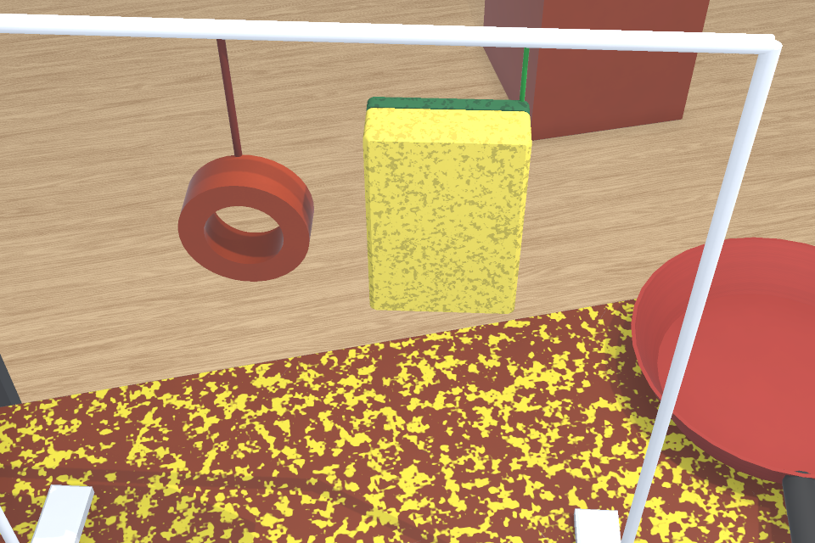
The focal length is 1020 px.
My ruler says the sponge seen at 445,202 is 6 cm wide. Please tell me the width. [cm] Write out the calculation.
Real size: about 6.0 cm, as given
So the width is 6.0 cm.
